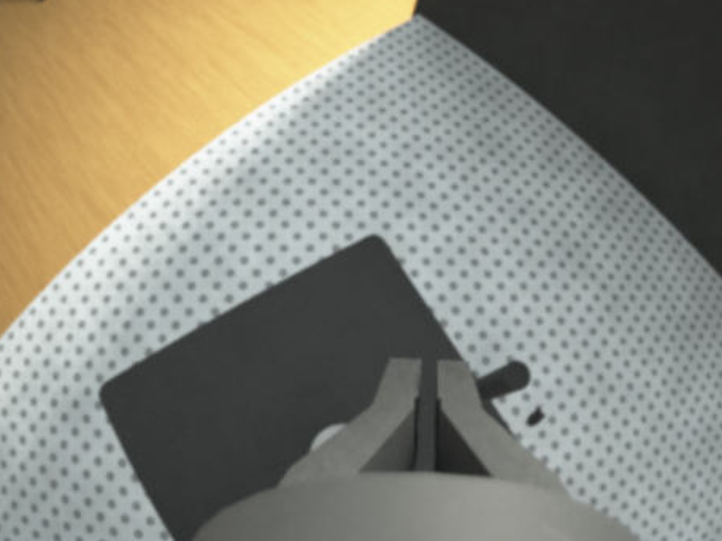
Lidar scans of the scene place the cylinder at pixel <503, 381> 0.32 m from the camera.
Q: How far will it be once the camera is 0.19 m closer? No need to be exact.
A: 0.13 m.
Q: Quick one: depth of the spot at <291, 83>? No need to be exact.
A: 1.43 m.
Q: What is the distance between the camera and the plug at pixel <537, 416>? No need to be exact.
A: 0.38 m.
